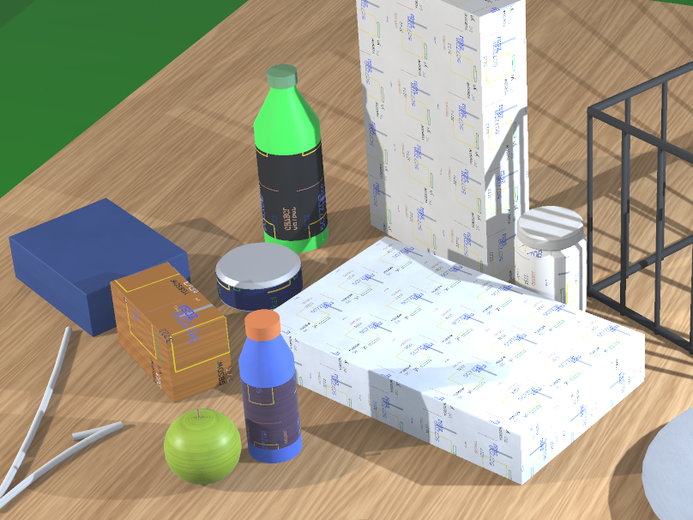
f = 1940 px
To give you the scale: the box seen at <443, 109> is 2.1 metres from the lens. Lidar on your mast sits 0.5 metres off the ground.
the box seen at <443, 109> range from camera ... 2.1 metres
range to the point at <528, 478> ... 1.87 metres
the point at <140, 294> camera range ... 2.05 metres
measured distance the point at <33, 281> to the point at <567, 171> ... 0.66 metres
